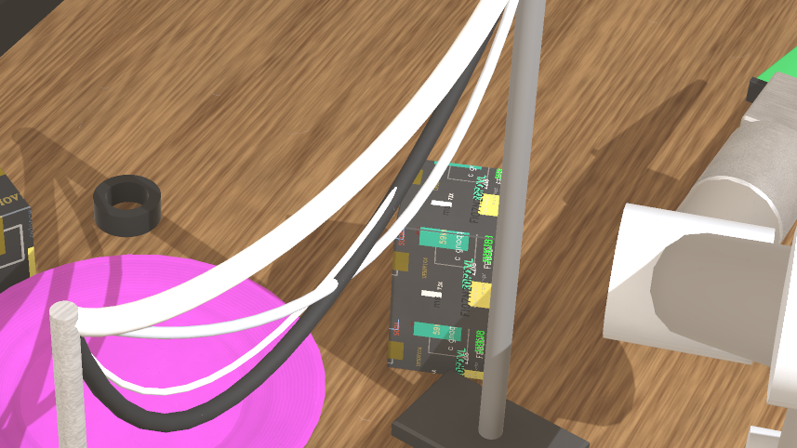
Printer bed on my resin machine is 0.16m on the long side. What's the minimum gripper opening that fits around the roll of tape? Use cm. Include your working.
Depth ≈ 162.4 cm
Endpoints: (93, 205), (160, 205)
Span in the image = 160 - 93 = 67 px
Focal length ≈ 2210 px
Physical span = depth × span in the image / focal length = 162.4 × 67 / 2210 = 4.9 cm
